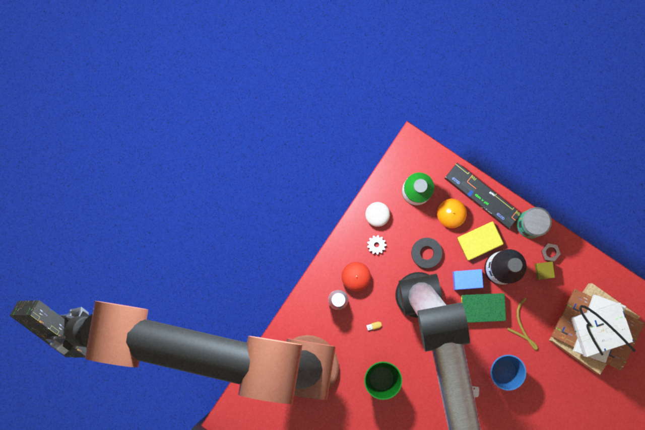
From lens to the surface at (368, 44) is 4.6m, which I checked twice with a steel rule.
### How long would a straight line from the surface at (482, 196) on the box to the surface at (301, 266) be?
0.84m

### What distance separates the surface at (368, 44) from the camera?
4.6m from the camera.

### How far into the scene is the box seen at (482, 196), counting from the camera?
The depth is 3.87m.

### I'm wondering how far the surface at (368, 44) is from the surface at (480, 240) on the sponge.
I get 0.93m.

